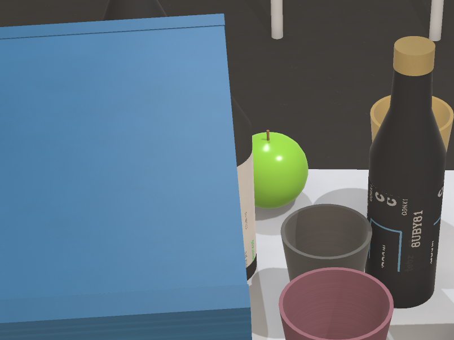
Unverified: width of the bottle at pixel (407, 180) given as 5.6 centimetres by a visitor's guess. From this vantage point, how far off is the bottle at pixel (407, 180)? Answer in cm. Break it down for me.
True size ≈ 5.8 cm
Edges: (369, 170), (444, 174)
Size in the image = sqrt((444 - 369)^2 + (174 - 170)^2) = 75 px
Focal length ≈ 1120 px
Depth = focal length * true size / size in the image = 1120 * 5.8 / 75 = 86.6 cm
